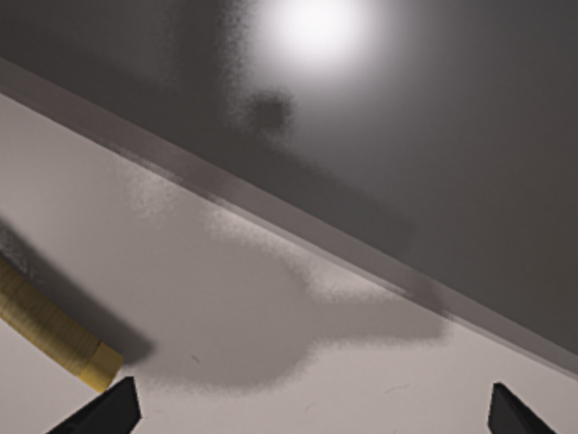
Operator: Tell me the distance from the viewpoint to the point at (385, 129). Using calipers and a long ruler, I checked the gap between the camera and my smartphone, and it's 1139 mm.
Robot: Roughly 910 mm
